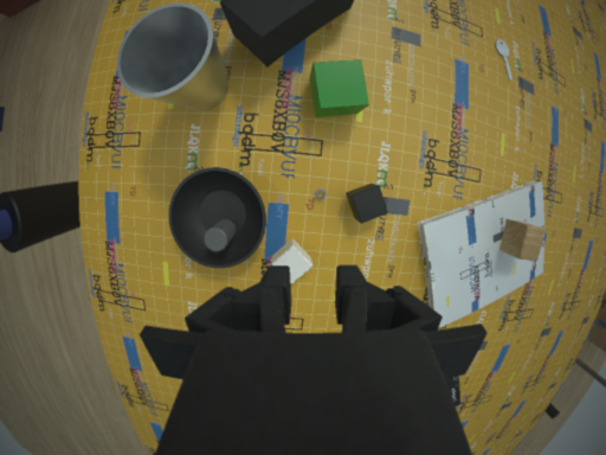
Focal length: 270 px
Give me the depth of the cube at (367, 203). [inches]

9.3

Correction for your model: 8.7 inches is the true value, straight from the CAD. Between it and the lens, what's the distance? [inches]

8.7

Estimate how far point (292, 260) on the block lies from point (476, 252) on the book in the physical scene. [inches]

7.7

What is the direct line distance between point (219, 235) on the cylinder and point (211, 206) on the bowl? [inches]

1.8

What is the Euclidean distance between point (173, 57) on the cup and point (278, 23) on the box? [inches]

3.5

